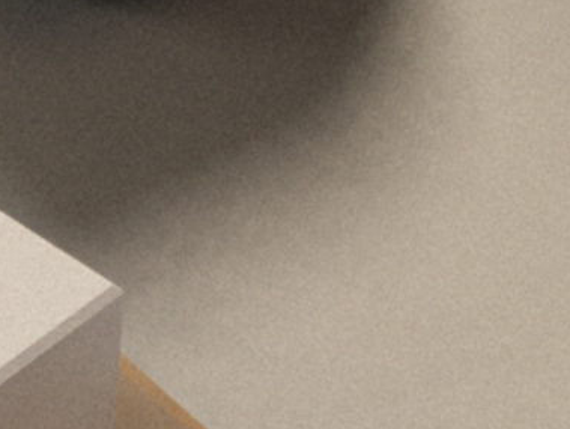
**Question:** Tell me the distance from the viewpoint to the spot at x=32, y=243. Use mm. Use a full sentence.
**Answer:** In camera coordinates, the spot at x=32, y=243 has a depth of 405 millimetres.

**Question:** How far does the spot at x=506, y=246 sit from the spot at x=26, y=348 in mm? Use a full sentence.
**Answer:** In the real scene, the spot at x=26, y=348 and the spot at x=506, y=246 are separated by 107 millimetres, point to point.

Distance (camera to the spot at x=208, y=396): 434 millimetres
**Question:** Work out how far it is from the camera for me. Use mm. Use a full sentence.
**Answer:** Measured from the camera, the spot at x=208, y=396 is 434 millimetres away.

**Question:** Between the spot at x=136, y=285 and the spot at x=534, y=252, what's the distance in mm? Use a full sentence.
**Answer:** The 3D distance between the spot at x=136, y=285 and the spot at x=534, y=252 comes to 67 millimetres.

